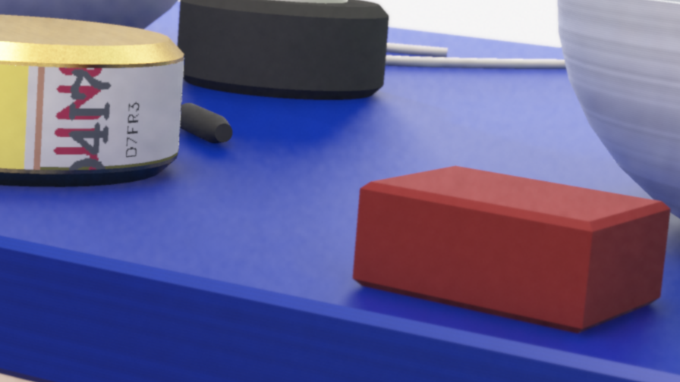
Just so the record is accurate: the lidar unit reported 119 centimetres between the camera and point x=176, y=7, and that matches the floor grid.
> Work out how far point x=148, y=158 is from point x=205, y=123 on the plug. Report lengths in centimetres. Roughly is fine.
About 9 centimetres.
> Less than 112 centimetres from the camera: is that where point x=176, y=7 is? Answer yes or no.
No.
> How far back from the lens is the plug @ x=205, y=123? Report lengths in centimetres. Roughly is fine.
About 58 centimetres.
